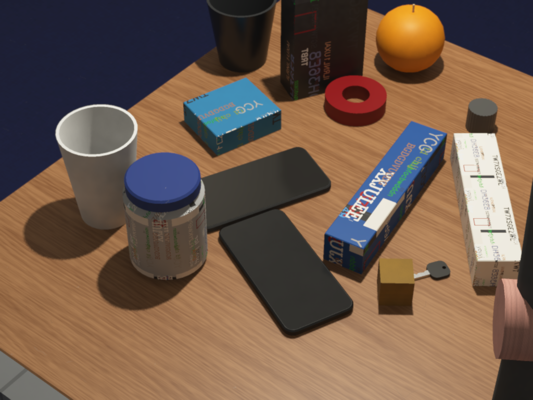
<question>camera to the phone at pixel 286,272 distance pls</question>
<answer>1.08 m</answer>
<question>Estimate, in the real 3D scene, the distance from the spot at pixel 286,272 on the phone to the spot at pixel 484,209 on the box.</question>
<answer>0.21 m</answer>
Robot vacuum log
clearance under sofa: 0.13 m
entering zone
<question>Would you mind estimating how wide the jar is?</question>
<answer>0.08 m</answer>
